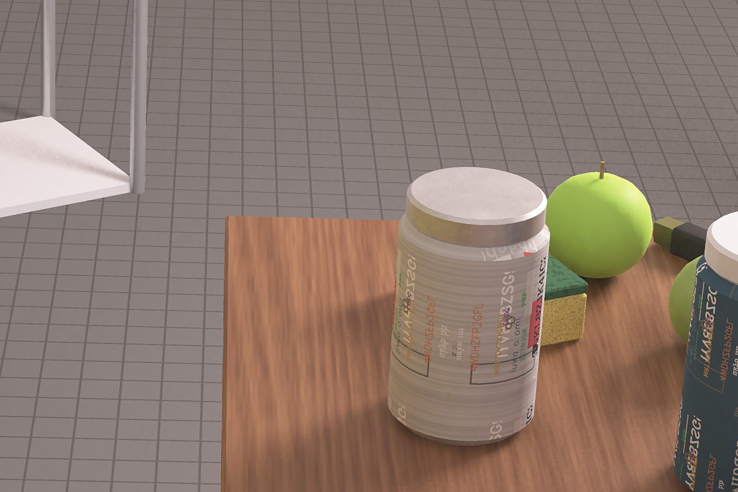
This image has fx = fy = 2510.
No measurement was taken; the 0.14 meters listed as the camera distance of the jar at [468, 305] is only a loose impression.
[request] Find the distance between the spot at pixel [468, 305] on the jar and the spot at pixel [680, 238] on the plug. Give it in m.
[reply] 0.29 meters
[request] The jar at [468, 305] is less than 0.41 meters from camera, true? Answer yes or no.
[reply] no
